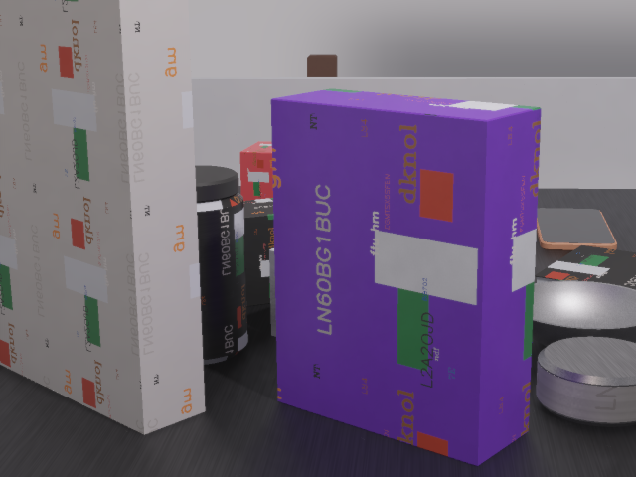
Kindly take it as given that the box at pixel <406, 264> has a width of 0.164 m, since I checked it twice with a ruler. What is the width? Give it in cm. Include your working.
True span = 16.4 cm, as given
Answer: 16.4 cm
